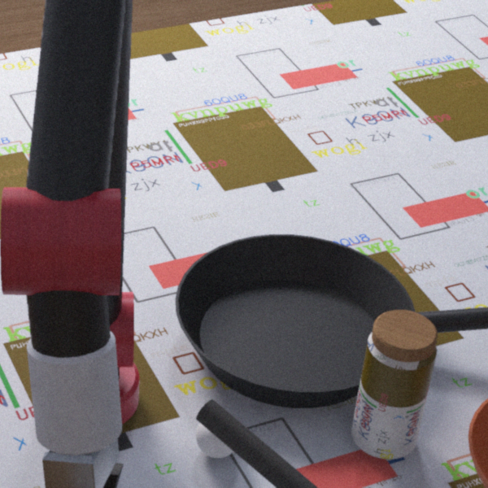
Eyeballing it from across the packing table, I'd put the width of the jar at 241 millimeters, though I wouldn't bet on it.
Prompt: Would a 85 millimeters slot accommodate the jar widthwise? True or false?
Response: True

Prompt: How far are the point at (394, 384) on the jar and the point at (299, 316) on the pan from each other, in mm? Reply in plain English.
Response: About 226 millimeters apart.

